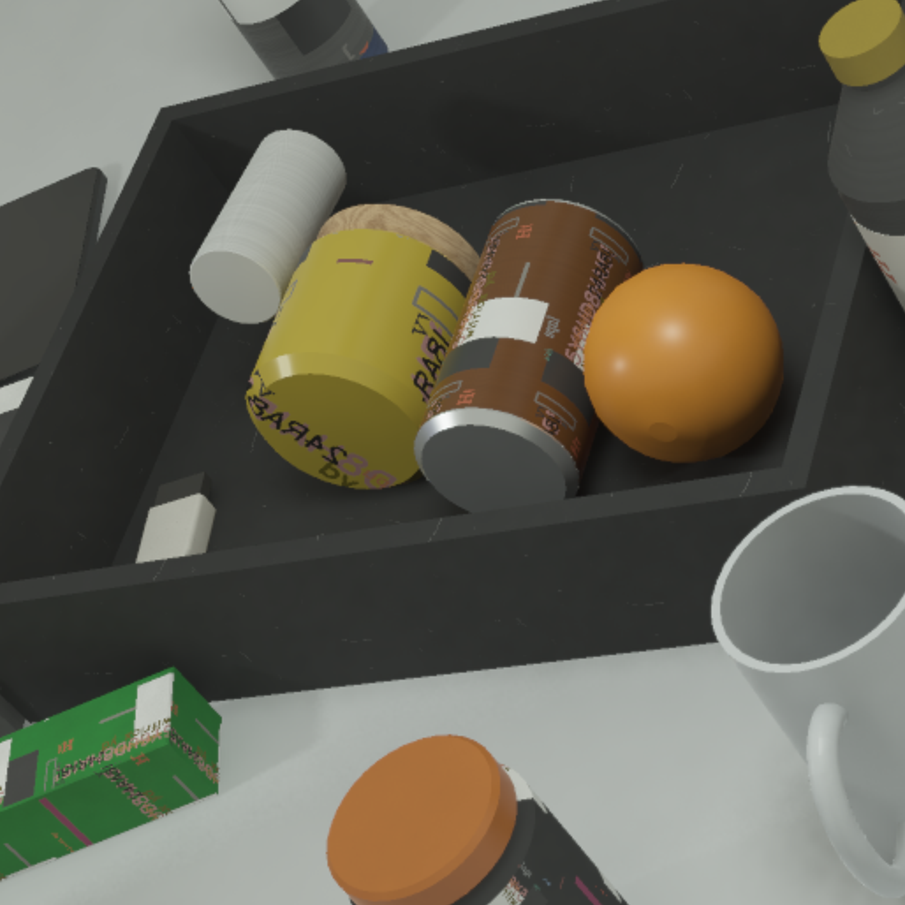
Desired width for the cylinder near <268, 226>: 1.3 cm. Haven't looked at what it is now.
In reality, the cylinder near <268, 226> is 3.8 cm wide.
